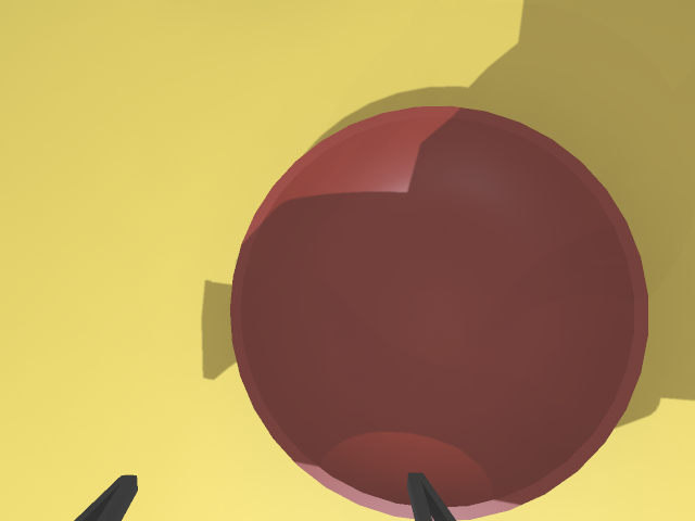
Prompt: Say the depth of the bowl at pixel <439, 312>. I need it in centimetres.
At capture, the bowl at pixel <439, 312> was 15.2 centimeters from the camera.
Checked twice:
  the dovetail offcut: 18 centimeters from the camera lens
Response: It's 15.2 centimeters, as stated.

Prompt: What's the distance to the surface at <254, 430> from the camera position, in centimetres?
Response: It's 16.2 centimeters away.

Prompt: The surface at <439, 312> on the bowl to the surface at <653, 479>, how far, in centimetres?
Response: 6.5 centimeters

